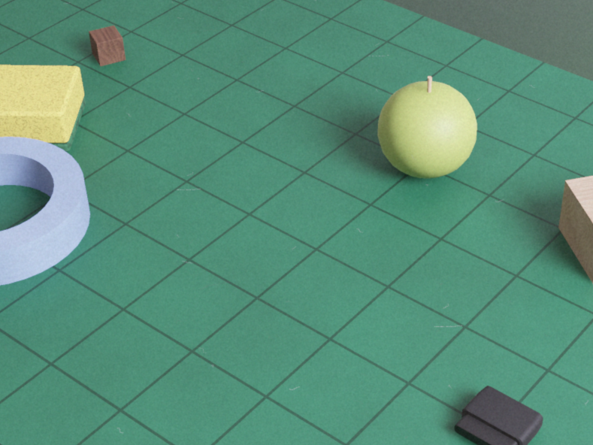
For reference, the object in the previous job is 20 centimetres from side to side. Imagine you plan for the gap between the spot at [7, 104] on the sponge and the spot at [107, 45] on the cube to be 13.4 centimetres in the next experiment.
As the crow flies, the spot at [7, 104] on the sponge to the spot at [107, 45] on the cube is 10.6 centimetres.
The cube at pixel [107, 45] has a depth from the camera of 85.3 centimetres.
